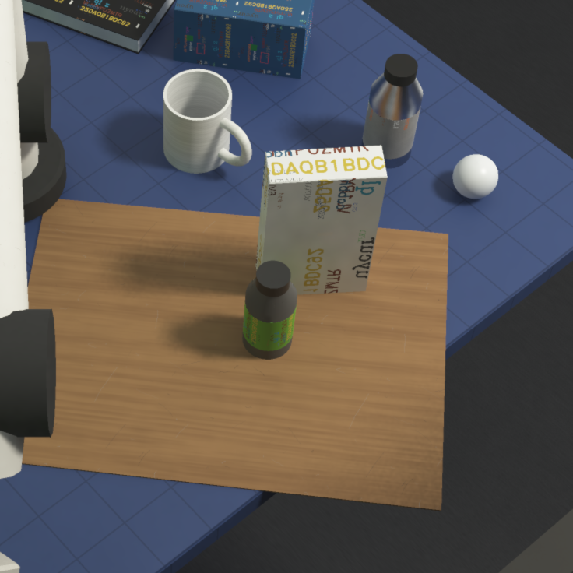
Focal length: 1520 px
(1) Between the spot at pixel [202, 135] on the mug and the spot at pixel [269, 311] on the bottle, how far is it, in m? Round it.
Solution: approximately 0.2 metres
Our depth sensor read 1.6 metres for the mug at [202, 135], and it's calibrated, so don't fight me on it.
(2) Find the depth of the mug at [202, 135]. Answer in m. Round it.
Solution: 1.6 metres
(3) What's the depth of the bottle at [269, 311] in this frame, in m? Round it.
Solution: approximately 1.4 metres
